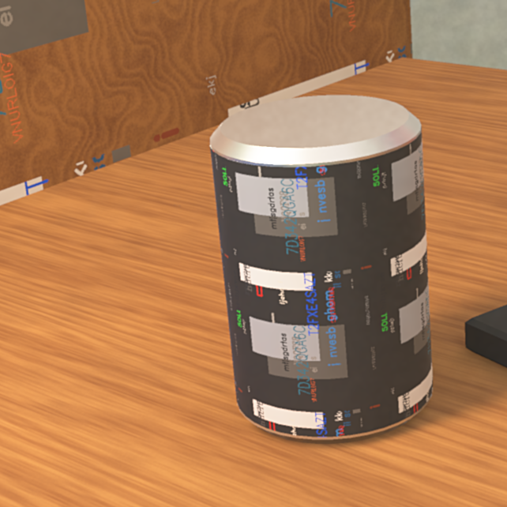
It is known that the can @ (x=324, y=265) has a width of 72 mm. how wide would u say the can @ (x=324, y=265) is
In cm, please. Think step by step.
Real size ~ 7.2 cm (given)
So the width is 7.2 cm.
